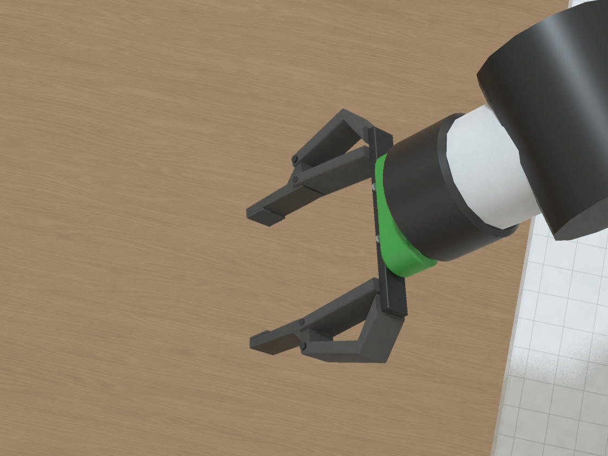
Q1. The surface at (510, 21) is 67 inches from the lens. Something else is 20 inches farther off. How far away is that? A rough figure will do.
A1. 87 inches

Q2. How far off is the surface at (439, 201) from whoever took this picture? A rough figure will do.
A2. ~25 inches

